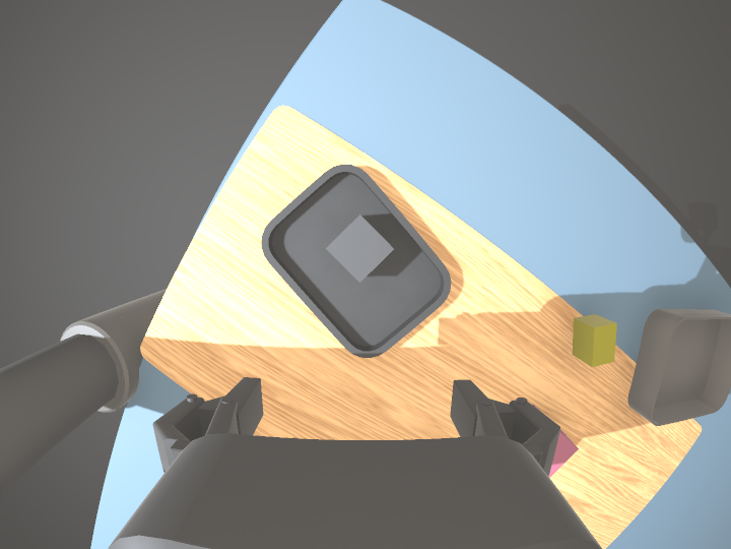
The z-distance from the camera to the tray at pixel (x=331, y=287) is 28 cm.
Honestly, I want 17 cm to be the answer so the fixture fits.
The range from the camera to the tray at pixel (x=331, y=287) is 28 cm.
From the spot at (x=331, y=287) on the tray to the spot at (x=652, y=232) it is 30 cm.
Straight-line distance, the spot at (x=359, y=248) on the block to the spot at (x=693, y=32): 214 cm.
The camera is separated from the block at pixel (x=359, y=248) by 25 cm.
